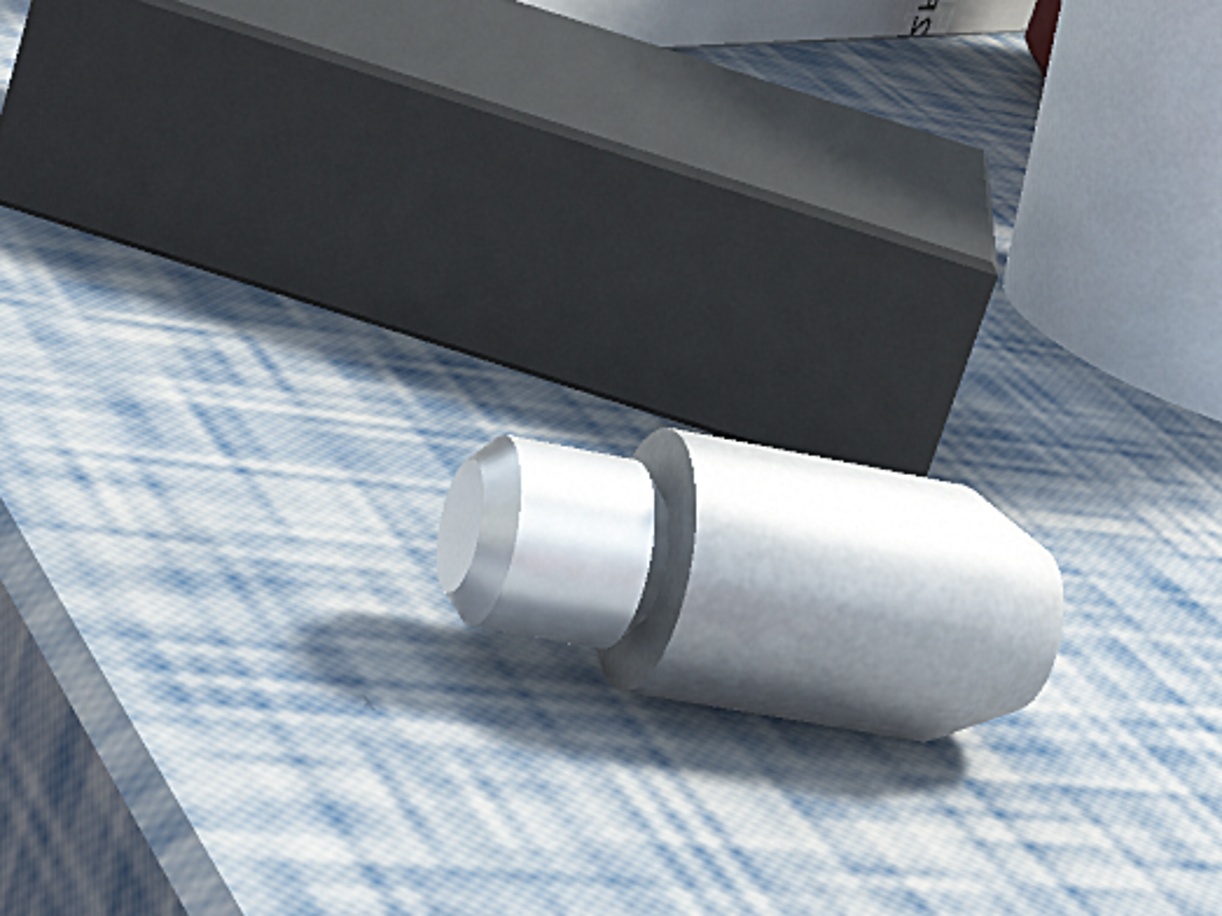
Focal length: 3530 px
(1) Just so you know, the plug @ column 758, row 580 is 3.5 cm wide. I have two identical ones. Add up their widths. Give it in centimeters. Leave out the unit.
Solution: 7
